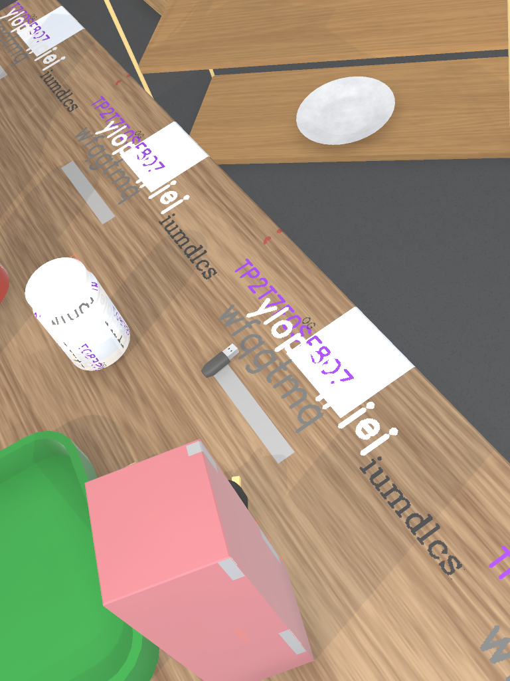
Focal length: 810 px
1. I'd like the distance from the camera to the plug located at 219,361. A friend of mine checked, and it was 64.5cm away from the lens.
64.5cm
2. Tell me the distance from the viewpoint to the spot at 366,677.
49.3cm
